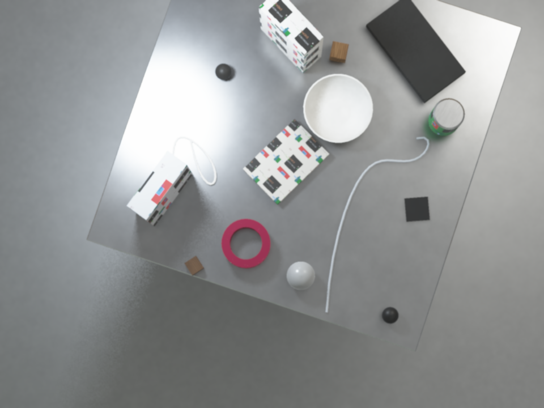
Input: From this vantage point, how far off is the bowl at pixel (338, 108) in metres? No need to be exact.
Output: 3.2
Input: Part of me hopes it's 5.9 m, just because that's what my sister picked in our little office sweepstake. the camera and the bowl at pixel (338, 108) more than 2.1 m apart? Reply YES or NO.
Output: YES
